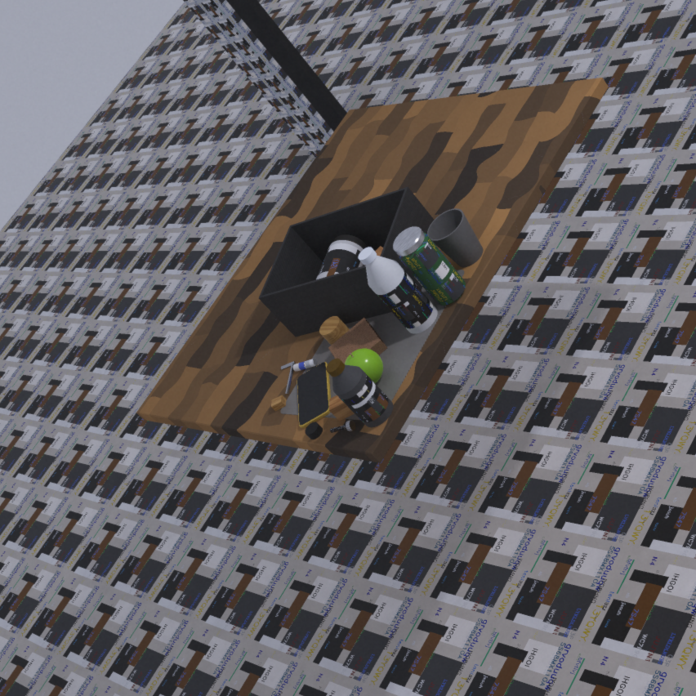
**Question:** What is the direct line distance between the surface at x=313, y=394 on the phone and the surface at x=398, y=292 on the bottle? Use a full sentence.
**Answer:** As the crow flies, the surface at x=313, y=394 on the phone to the surface at x=398, y=292 on the bottle is 0.27 m.

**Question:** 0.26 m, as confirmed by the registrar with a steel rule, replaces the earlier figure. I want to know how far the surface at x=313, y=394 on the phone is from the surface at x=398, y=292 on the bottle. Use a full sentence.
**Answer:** The segment joining the surface at x=313, y=394 on the phone and the surface at x=398, y=292 on the bottle has a length of 0.26 m.

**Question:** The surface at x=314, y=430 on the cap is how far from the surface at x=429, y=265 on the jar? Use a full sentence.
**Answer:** The distance from the surface at x=429, y=265 on the jar to the surface at x=314, y=430 on the cap is 0.35 m.

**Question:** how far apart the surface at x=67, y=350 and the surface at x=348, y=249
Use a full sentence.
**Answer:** Going straight from the surface at x=67, y=350 to the surface at x=348, y=249 covers 2.93 m.

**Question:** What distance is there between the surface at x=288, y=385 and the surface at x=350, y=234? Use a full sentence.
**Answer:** Measured in 3D, the distance from the surface at x=288, y=385 to the surface at x=350, y=234 is 0.33 m.

